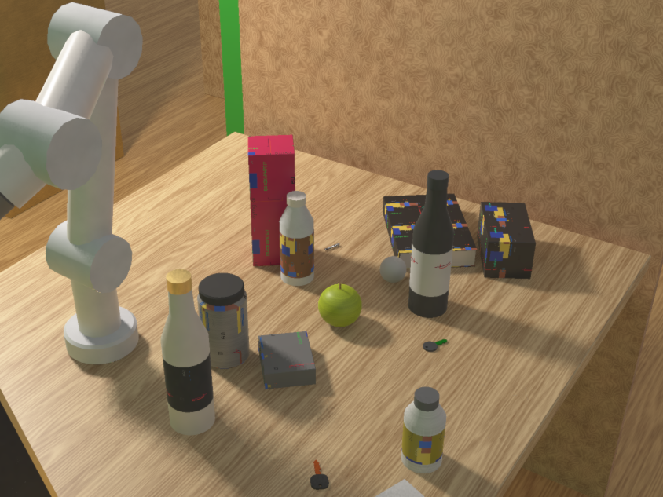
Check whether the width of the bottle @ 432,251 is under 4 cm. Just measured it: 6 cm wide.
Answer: no
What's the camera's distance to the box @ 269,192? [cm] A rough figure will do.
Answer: Depth: 151 cm.
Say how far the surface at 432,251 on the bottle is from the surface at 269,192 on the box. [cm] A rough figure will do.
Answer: Straight line: 29 cm.
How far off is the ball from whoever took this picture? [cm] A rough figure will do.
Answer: 151 cm from the camera.
